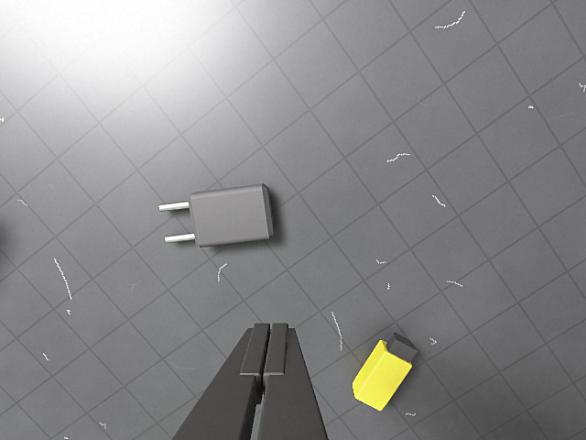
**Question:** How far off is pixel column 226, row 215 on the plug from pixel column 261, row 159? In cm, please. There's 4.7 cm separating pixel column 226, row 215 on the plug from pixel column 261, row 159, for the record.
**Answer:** It's 4.7 cm, as stated.

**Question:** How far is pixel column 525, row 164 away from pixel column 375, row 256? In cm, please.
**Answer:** 12.1 cm

